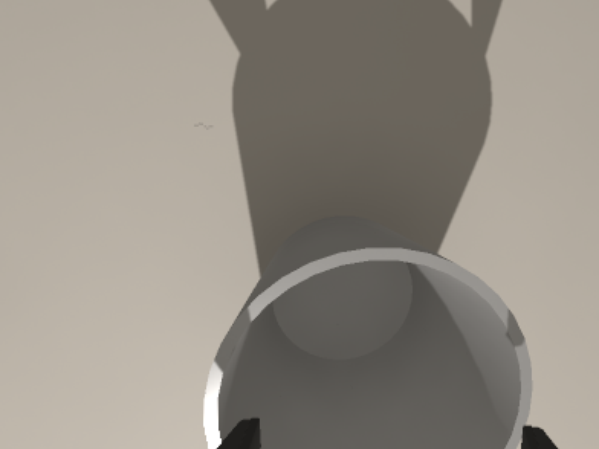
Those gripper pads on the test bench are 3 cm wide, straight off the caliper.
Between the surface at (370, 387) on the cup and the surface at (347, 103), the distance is 9.6 cm.
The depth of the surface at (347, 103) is 20.5 cm.
